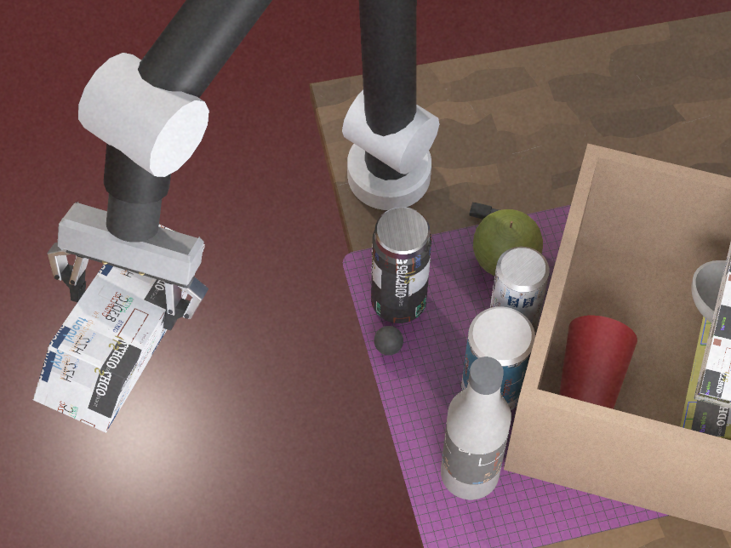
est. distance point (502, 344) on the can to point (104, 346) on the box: 42 centimetres
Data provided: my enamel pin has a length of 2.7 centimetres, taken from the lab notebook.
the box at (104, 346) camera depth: 131 centimetres
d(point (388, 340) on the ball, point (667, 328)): 30 centimetres
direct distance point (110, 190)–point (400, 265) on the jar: 38 centimetres
